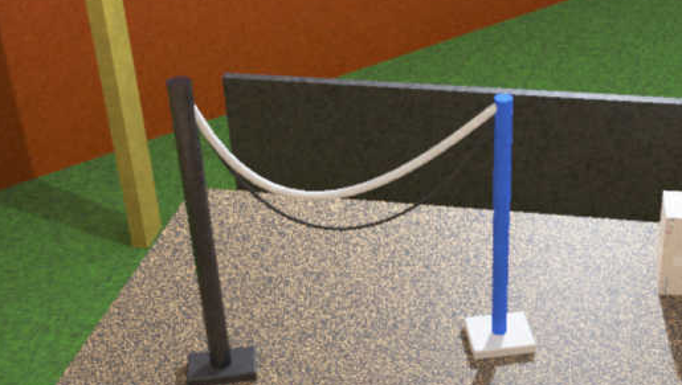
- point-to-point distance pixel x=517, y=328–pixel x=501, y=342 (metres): 0.04
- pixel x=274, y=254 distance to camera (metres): 1.63
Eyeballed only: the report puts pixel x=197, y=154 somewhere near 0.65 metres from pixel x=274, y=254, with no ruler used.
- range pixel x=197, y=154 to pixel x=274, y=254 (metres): 0.43
